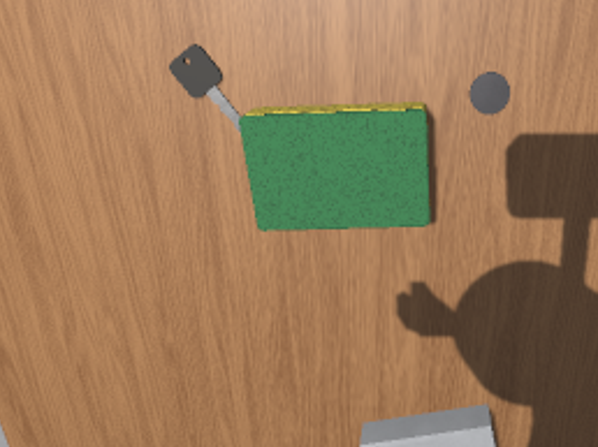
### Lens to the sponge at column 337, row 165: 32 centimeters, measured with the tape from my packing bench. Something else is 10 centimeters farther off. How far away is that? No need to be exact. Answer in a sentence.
That would be 42 centimeters.

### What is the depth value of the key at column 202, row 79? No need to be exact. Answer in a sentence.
In camera coordinates, the key at column 202, row 79 has a depth of 34 centimeters.

